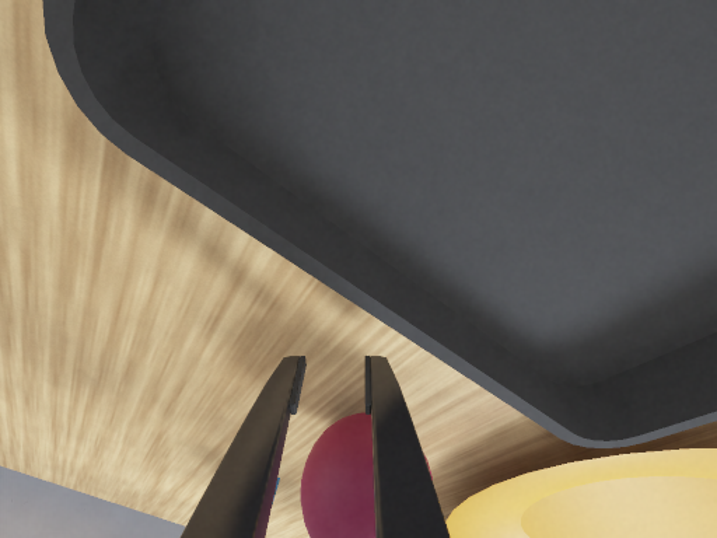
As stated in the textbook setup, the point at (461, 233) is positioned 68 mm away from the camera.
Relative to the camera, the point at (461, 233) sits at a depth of 68 mm.
